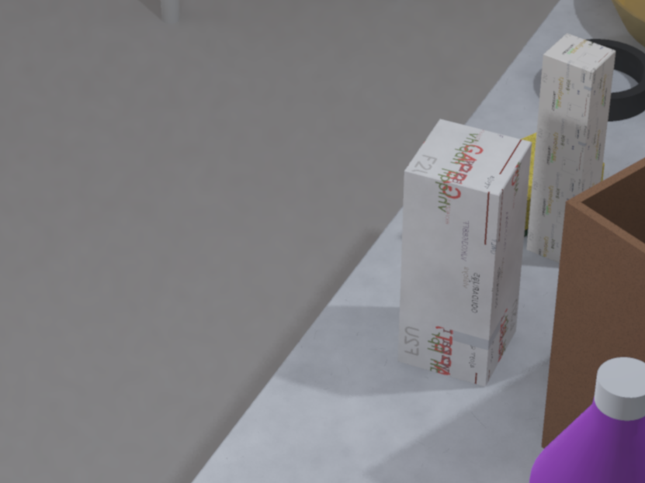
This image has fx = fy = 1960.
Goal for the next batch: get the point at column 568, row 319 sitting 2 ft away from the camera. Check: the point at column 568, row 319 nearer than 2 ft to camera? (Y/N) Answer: N
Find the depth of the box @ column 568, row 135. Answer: approximately 5 ft
